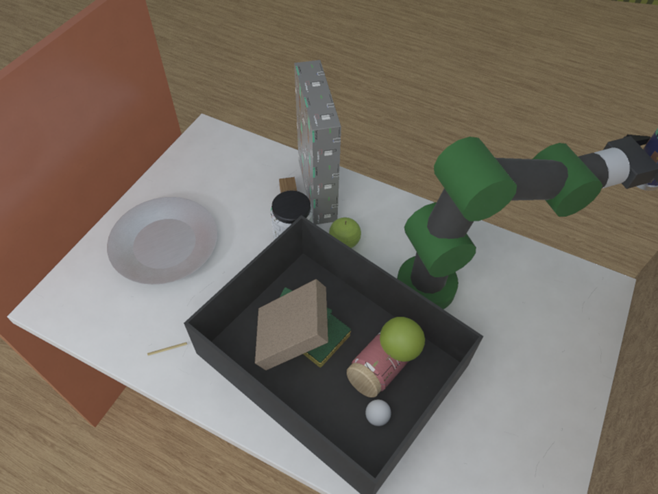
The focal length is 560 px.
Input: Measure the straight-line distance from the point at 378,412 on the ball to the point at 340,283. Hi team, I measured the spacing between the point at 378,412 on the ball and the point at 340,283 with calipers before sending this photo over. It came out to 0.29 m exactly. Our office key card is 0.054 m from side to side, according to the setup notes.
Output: 0.29 m
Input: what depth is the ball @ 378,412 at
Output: about 0.95 m
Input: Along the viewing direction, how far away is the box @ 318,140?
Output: about 1.03 m
